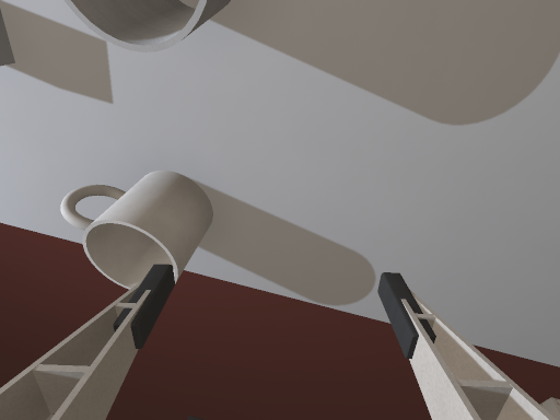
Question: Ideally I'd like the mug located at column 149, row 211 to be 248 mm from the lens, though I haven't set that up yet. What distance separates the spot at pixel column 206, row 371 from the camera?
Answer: 2321 mm

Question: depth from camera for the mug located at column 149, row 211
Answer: 233 mm

